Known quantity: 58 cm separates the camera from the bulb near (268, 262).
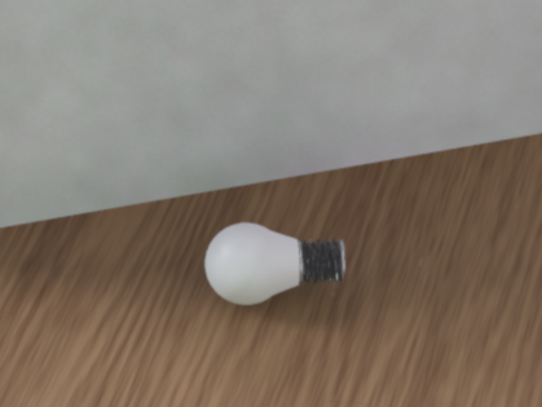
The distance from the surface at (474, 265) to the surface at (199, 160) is 9 cm.
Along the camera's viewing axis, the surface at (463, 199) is 62.9 cm out.
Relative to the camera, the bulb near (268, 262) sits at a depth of 58 cm.
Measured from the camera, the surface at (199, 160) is 61.7 cm away.
